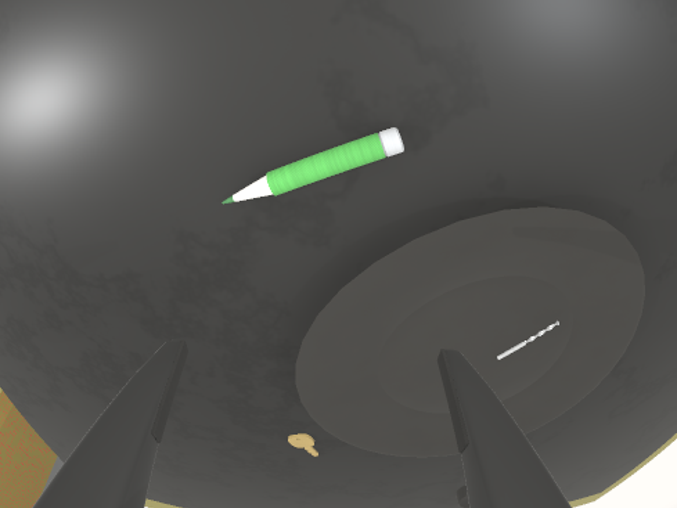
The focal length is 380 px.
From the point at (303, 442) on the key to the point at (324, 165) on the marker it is 28 centimeters.
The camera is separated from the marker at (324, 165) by 17 centimeters.
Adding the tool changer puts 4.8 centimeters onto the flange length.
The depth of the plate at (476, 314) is 23 centimeters.
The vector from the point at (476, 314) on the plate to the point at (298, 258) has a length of 12 centimeters.
